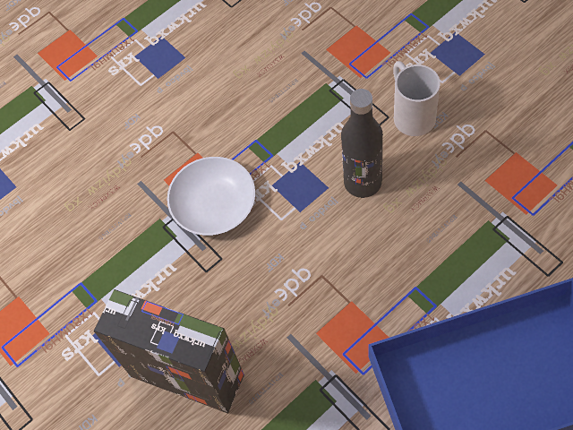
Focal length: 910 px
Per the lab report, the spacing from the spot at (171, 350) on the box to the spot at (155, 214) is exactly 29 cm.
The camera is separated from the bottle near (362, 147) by 102.4 cm.
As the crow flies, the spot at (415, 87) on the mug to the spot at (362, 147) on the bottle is 17.4 cm.
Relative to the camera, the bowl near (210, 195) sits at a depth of 114.4 cm.
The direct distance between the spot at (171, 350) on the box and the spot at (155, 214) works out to 29 cm.
